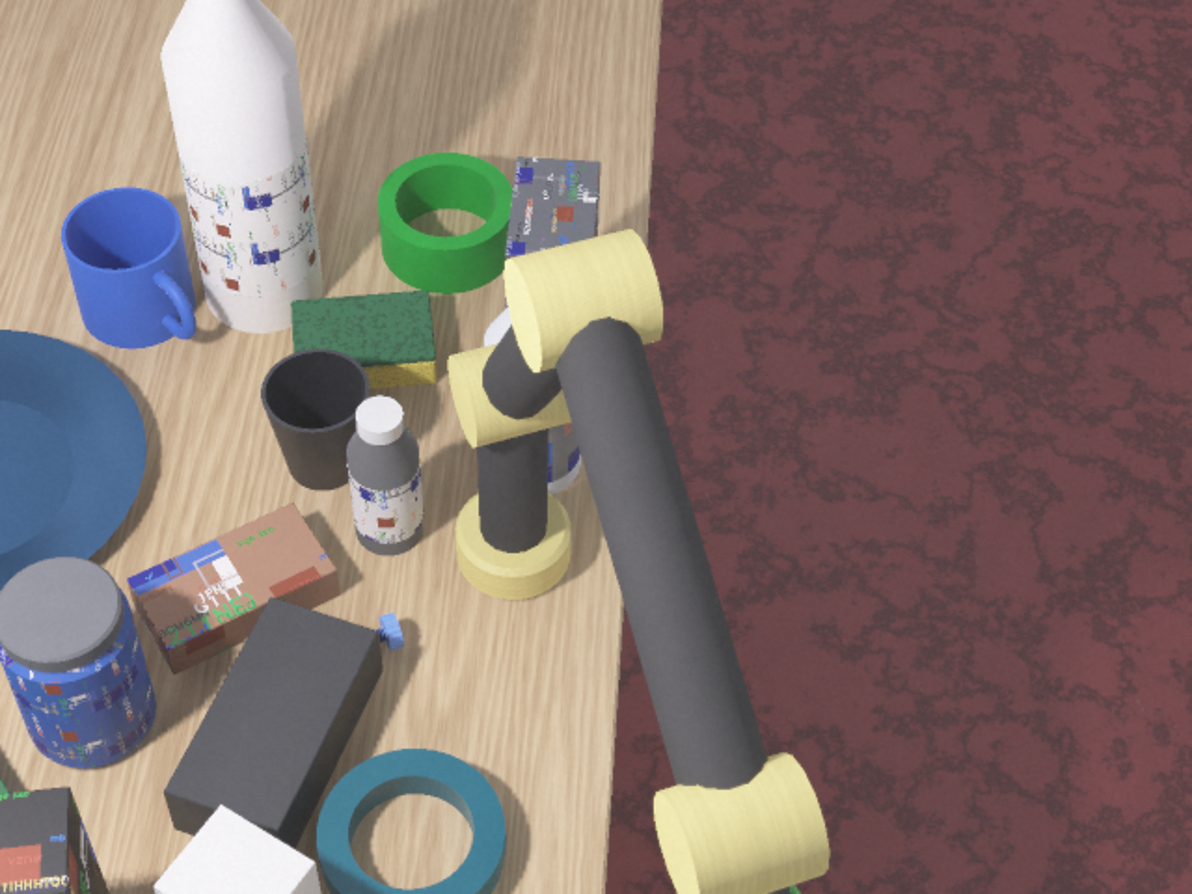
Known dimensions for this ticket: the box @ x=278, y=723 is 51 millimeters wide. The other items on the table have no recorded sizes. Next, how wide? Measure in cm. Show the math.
Actual size = 5.1 cm (from the question)
There's nothing to calculate: the width is 5.1 cm.
